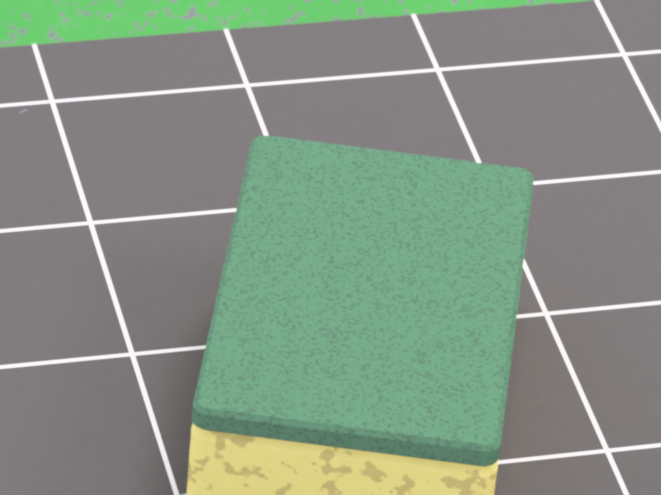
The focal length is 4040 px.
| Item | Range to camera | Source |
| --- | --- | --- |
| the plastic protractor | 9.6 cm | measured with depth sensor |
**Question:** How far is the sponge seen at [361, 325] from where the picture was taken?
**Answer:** It's roughly 85.5 cm from the lens.

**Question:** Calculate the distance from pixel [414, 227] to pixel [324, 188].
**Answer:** That's roughly 2.3 cm.

